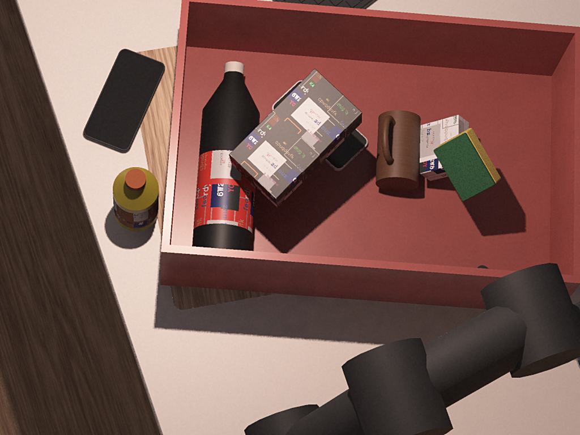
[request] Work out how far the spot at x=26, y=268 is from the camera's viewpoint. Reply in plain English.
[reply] Close to 3.7 m.
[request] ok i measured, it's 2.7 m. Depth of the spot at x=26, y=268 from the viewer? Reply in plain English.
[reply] The camera is 2.7 m from the spot at x=26, y=268.
